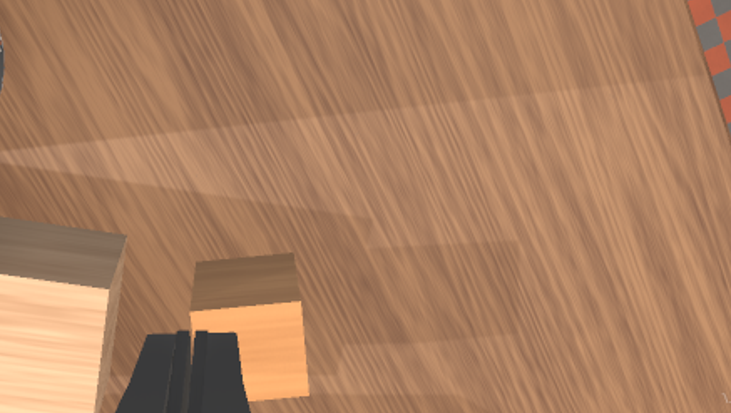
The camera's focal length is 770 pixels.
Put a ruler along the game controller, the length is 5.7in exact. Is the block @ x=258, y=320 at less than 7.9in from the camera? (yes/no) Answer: no
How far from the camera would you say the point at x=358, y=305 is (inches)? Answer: 11.1in
